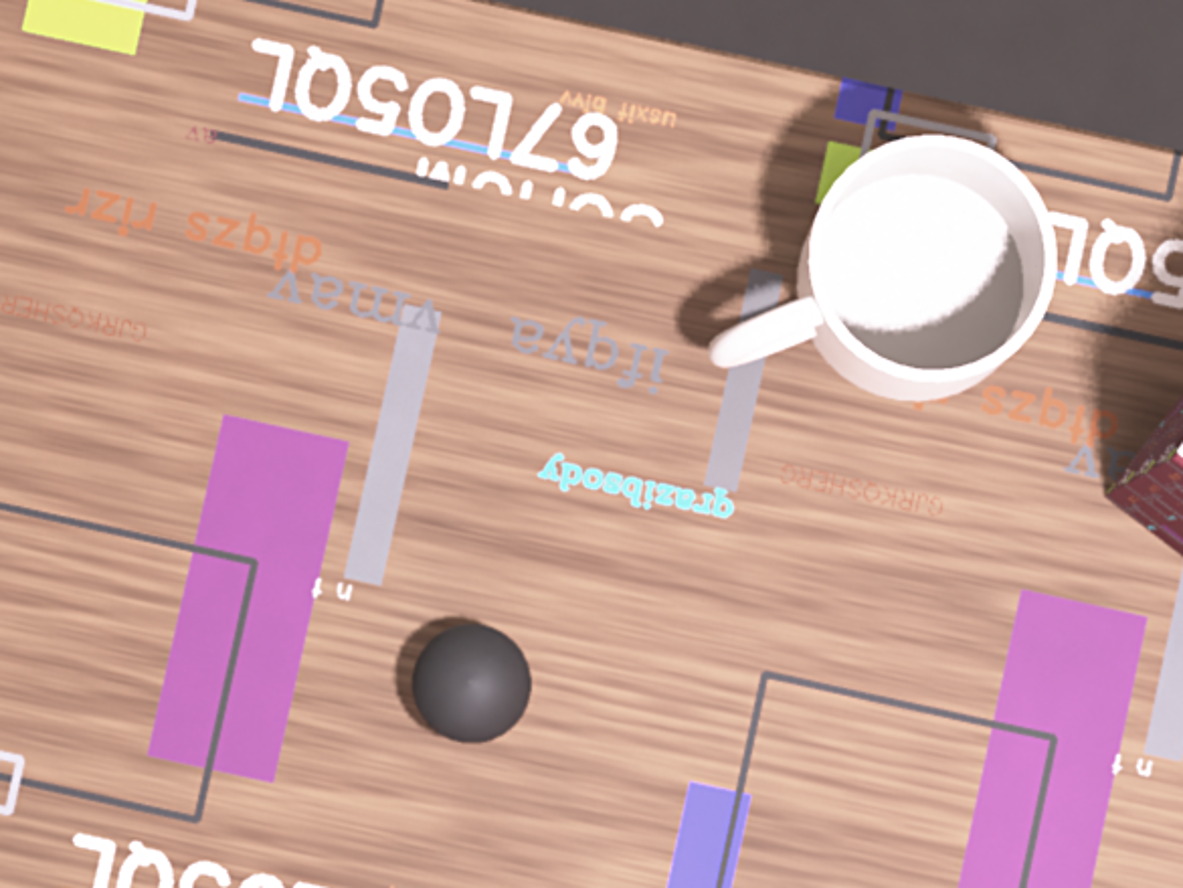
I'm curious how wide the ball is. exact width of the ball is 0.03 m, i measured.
I'll go with the given 0.03 m.
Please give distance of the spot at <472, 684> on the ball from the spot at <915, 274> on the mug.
I get 0.16 m.
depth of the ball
It's 1.48 m away.
